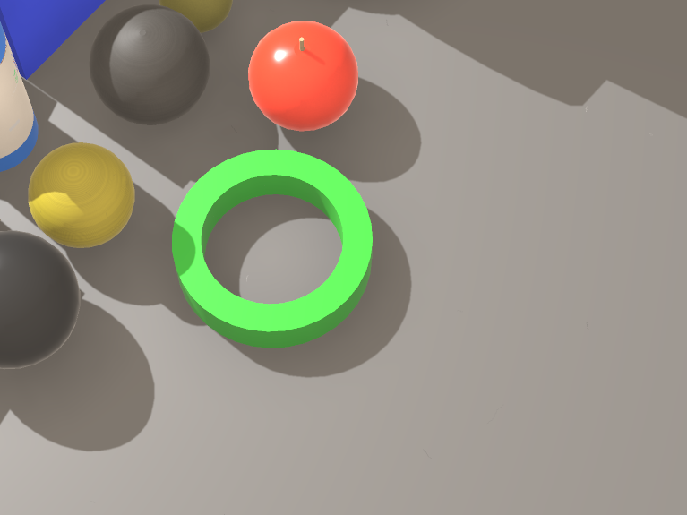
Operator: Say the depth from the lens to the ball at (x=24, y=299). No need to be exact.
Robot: about 78 centimeters
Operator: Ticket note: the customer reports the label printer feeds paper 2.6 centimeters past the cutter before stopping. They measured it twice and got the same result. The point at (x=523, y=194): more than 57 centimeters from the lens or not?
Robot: yep
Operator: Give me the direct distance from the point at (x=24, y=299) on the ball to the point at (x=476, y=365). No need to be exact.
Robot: about 24 centimeters
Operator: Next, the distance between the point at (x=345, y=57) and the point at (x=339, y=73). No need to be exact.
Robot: about 1 centimeter
